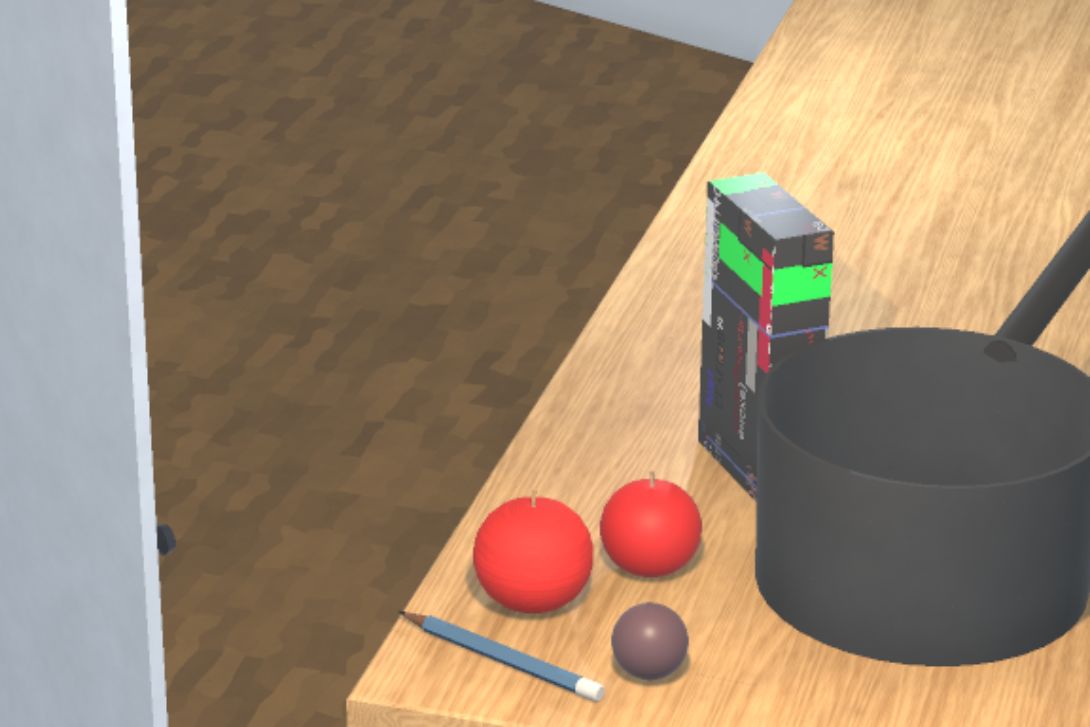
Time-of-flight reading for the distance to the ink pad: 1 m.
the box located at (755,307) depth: 1.85 m.
